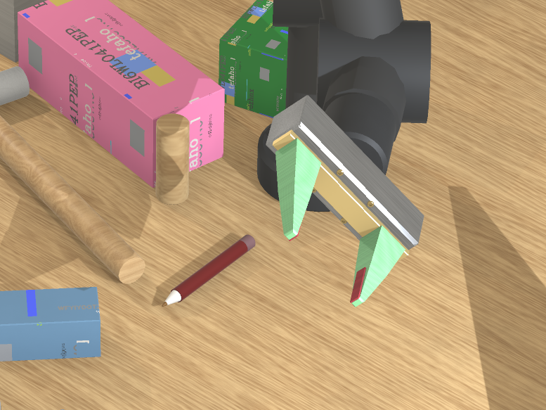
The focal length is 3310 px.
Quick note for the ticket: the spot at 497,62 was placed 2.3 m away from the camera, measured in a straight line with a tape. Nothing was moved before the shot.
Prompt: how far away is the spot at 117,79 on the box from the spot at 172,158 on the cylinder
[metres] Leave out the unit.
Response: 0.07

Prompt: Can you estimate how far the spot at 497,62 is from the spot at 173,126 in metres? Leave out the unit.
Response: 0.28

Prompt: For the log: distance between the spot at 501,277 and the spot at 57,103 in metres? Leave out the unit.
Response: 0.34

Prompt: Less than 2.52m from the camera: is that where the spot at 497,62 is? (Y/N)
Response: Y

